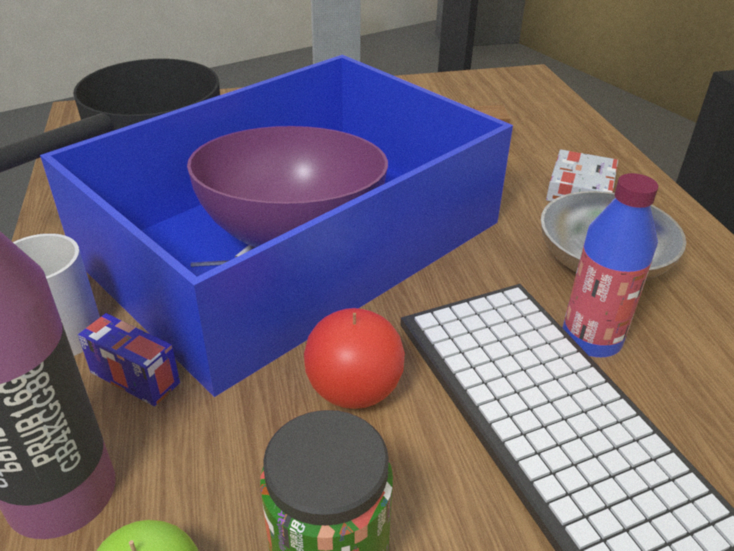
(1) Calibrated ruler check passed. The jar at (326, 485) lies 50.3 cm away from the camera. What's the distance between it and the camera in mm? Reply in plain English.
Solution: The jar at (326, 485) has a depth from the camera of 503 millimeters.
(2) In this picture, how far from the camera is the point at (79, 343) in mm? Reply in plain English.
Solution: The camera depth at the point at (79, 343) is 782 millimeters.
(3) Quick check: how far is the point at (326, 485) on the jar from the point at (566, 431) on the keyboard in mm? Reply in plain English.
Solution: As the crow flies, the point at (326, 485) on the jar to the point at (566, 431) on the keyboard is 290 millimeters.
